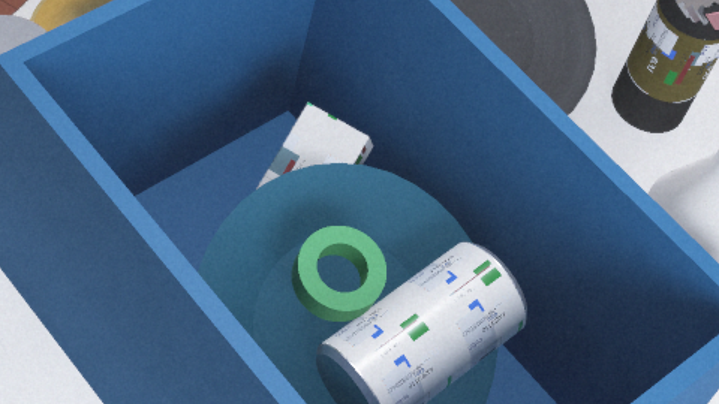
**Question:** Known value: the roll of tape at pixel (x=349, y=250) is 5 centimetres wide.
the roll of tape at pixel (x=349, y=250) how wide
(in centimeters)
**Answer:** 5 centimetres

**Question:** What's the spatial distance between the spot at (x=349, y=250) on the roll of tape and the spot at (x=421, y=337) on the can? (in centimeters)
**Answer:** 7 centimetres

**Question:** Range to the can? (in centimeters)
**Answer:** 87 centimetres

